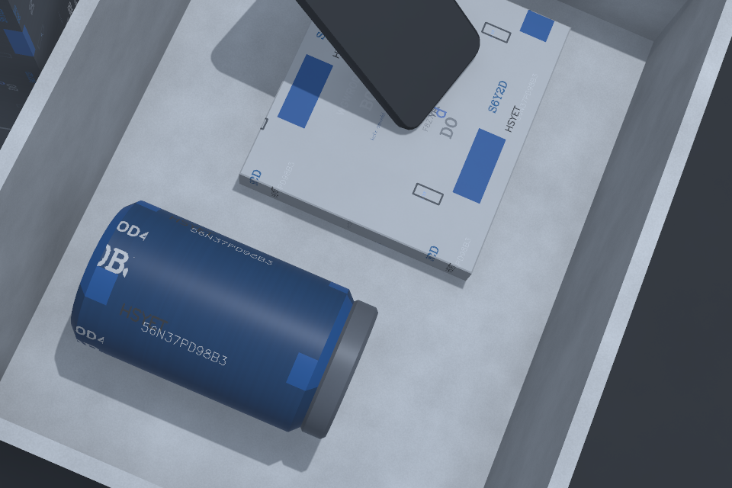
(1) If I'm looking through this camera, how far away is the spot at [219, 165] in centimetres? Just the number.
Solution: 73.8
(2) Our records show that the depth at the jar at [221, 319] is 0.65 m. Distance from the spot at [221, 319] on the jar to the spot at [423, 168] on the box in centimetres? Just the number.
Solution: 17.5
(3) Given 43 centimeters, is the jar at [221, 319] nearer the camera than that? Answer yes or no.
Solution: no
